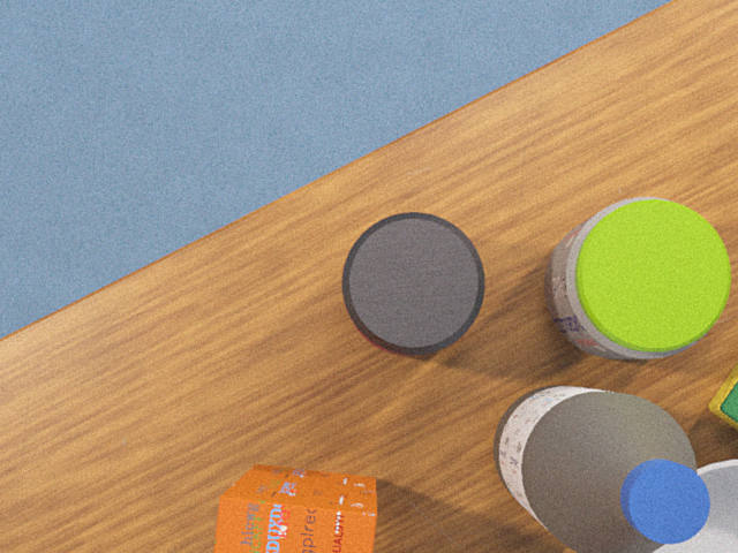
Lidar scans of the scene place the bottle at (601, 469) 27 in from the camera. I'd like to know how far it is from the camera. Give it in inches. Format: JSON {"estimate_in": 27}
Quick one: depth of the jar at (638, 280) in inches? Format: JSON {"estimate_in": 33}
